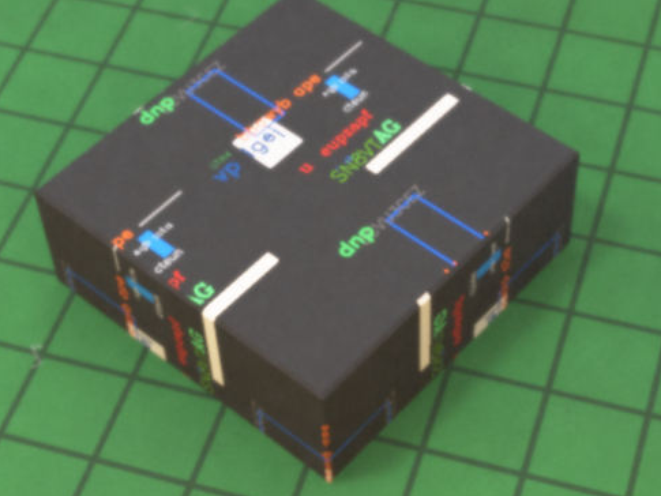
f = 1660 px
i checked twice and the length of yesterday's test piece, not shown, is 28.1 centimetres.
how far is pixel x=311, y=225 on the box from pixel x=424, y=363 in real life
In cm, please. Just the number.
3.5
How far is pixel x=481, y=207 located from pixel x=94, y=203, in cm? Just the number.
7.5
